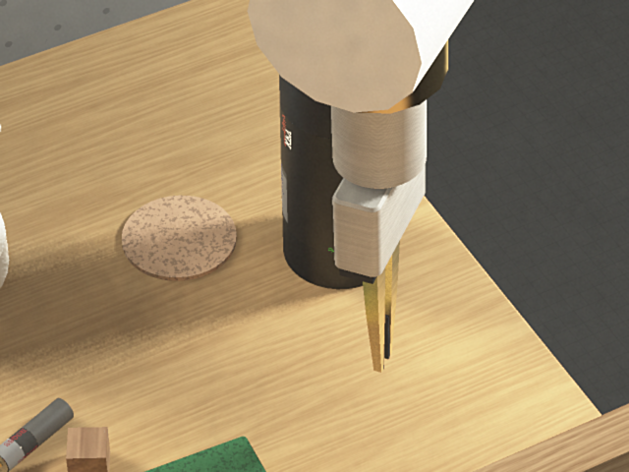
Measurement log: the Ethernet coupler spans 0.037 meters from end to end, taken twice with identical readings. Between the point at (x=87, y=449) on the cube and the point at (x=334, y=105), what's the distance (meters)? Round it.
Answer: Looks like 0.4 meters.
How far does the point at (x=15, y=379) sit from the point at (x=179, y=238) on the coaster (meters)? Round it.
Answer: roughly 0.2 meters
